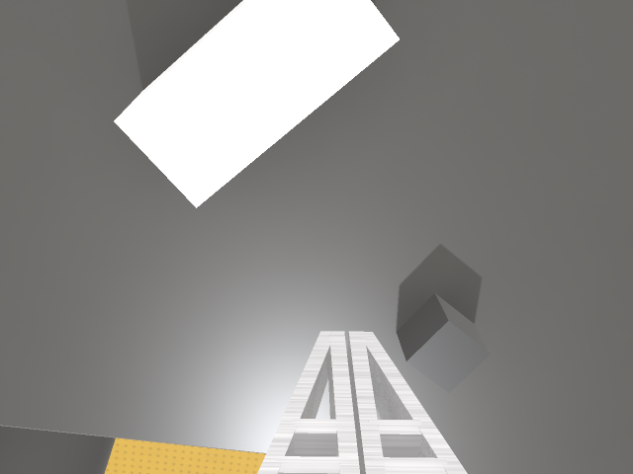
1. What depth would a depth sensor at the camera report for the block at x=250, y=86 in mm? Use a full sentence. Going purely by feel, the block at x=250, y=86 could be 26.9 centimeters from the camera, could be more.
The camera sees the block at x=250, y=86 at a depth of 195 mm.
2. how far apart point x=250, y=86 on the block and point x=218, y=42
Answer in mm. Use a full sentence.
The direct distance between point x=250, y=86 on the block and point x=218, y=42 works out to 15 mm.
